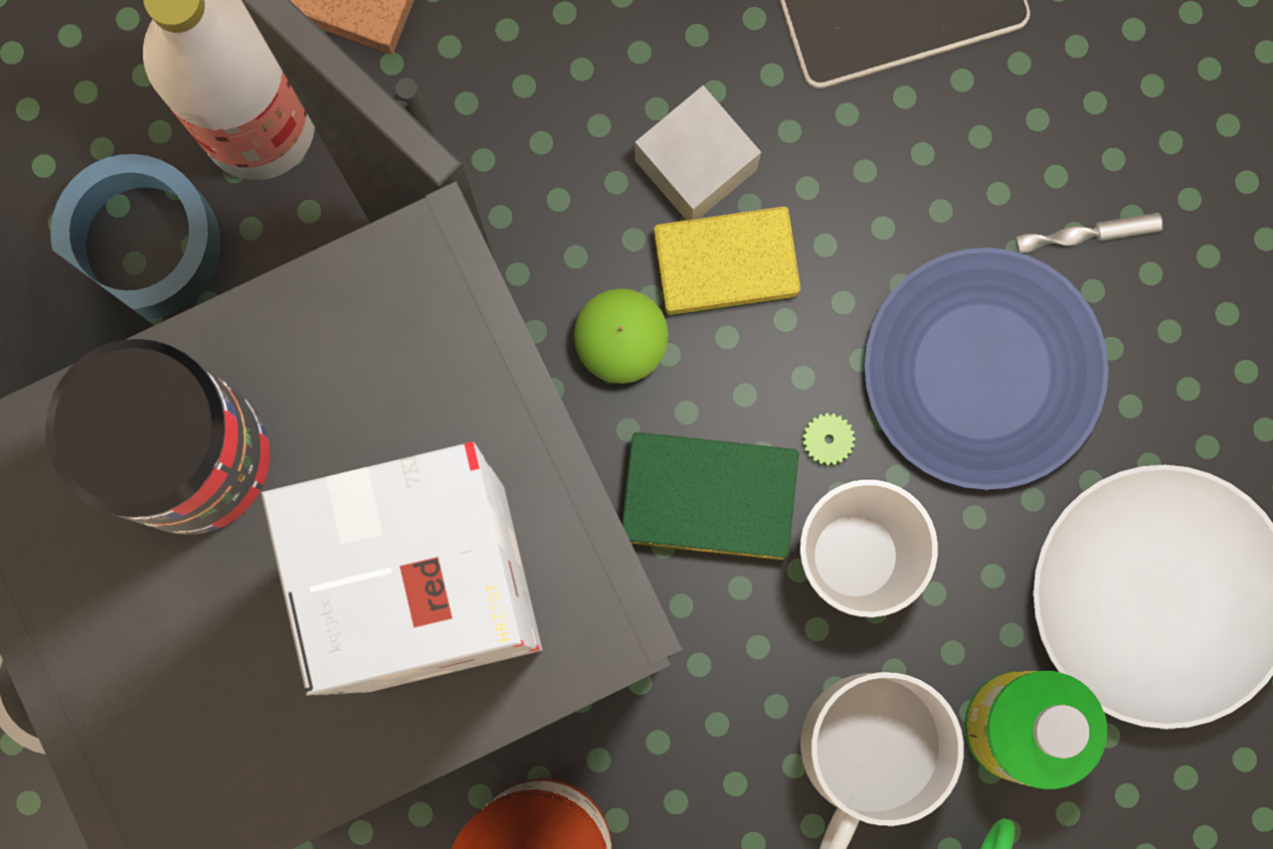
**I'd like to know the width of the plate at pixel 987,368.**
0.16 m

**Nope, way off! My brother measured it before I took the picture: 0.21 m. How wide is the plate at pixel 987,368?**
0.21 m

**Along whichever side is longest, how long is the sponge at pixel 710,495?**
0.14 m

